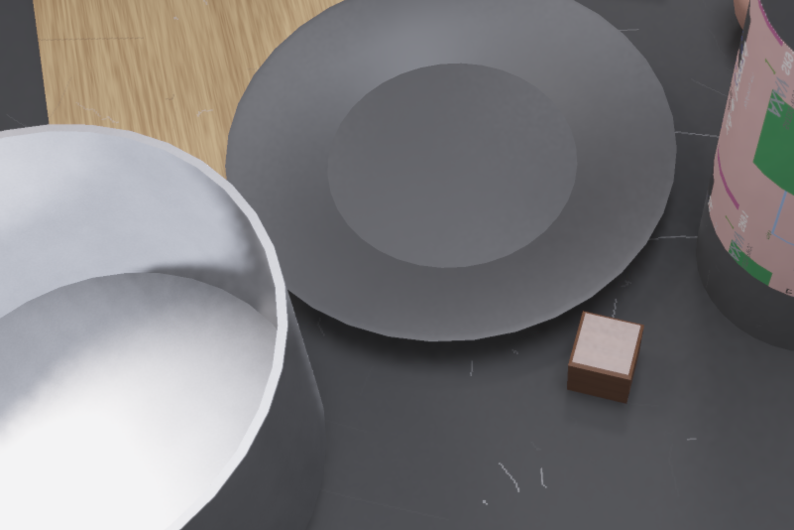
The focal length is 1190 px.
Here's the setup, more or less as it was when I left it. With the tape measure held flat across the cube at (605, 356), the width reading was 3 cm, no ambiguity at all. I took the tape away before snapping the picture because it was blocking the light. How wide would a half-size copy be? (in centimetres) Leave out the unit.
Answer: 1.5
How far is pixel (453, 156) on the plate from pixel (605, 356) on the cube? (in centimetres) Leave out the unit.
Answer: 15.1
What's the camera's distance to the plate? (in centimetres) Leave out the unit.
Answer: 62.9
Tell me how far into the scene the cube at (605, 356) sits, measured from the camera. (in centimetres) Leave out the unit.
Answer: 54.6
